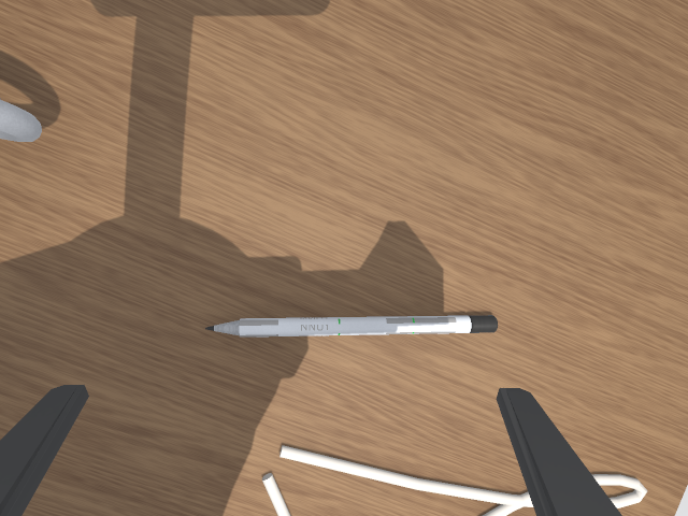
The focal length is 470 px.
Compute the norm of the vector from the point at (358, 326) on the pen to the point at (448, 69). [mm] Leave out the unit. 132
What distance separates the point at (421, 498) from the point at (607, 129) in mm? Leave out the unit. 210
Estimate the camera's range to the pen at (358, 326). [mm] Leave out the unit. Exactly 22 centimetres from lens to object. 220
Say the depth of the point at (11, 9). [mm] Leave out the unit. 205
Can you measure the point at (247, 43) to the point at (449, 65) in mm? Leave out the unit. 97
